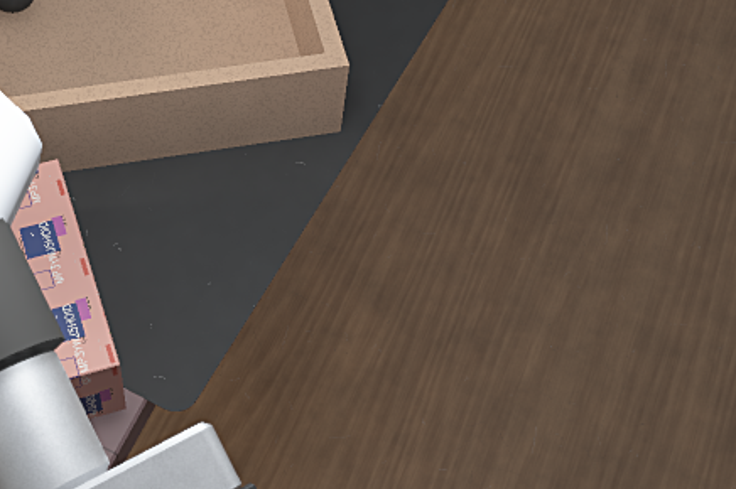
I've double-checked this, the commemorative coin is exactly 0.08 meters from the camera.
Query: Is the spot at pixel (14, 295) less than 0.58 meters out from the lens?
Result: Yes
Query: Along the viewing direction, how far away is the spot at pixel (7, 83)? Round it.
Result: 0.9 meters
